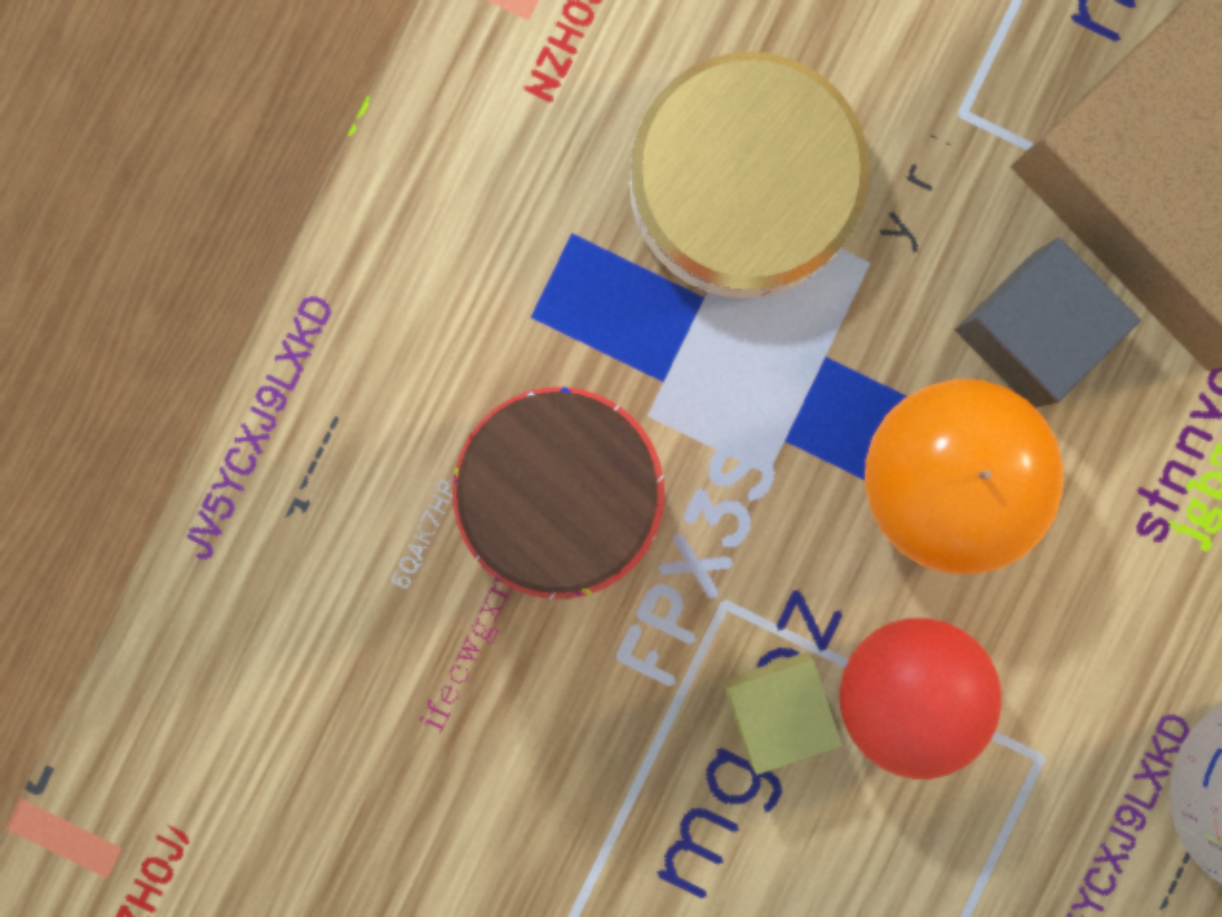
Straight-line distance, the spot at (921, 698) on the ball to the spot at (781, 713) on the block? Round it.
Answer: approx. 0.05 m
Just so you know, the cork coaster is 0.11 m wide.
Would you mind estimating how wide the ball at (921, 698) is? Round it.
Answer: approx. 0.05 m
